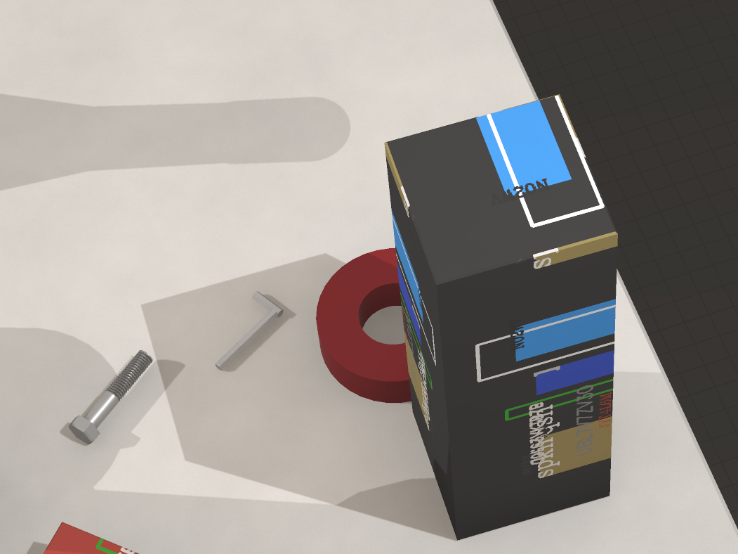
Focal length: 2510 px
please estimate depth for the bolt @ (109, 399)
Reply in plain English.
Seen from the camera, the bolt @ (109, 399) lies at a depth of 111.4 centimetres.
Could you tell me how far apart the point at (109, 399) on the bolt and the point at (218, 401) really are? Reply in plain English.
The 3D distance between the point at (109, 399) on the bolt and the point at (218, 401) comes to 4.8 centimetres.
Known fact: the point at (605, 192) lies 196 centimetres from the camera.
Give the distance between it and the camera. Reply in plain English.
The range from the camera to the point at (605, 192) is 196 centimetres.
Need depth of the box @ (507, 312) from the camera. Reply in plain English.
Relative to the camera, the box @ (507, 312) sits at a depth of 93.4 centimetres.
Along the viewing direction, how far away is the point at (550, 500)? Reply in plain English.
The point at (550, 500) has a depth from the camera of 107 centimetres.
